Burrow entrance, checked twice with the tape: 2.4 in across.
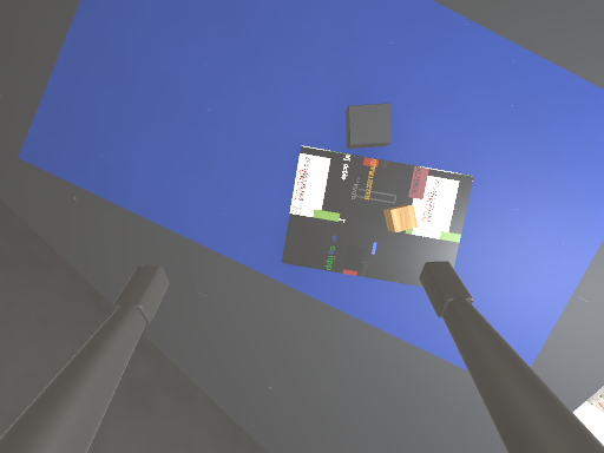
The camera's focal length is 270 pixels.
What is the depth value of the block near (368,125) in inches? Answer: 12 in.
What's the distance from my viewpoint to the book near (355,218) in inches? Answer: 12 in.
